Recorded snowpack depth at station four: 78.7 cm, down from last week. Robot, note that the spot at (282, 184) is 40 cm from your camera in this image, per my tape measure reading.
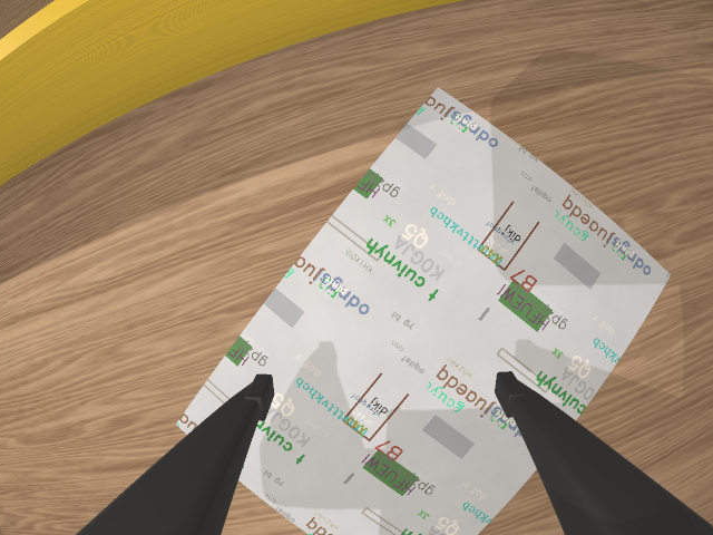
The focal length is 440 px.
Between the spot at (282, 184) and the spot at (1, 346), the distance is 42 cm.
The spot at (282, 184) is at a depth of 40 cm.
